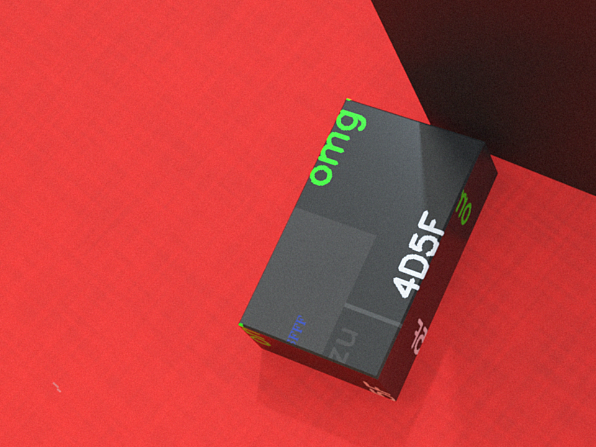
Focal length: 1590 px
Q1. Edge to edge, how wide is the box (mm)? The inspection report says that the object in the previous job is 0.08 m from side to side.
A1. In reality, the box is 63 millimeters wide.

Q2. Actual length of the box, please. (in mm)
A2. The longest visible dimension of the box is 98 millimeters.

